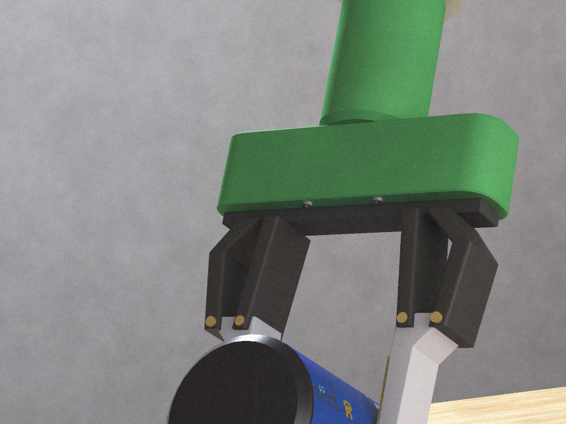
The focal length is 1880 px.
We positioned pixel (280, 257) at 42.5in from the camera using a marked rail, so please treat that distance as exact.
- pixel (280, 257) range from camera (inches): 42.5
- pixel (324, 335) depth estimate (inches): 183.3
